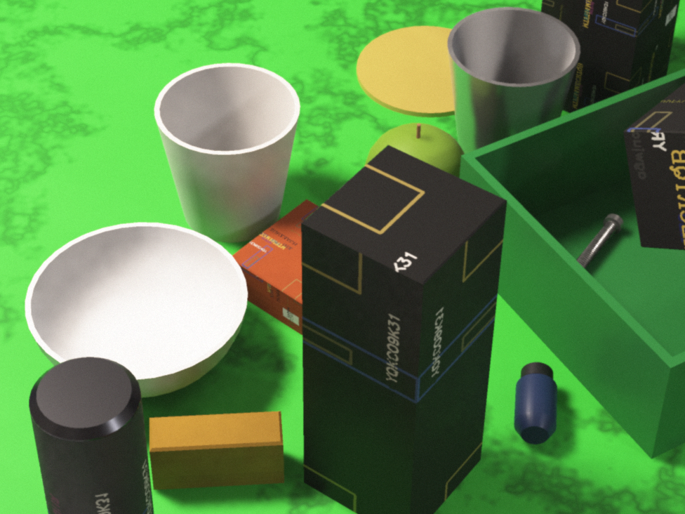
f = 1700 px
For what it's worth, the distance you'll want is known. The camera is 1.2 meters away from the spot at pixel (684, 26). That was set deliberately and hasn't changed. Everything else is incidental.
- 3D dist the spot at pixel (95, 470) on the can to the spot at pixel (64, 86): 0.434 meters
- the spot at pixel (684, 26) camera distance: 1.2 meters
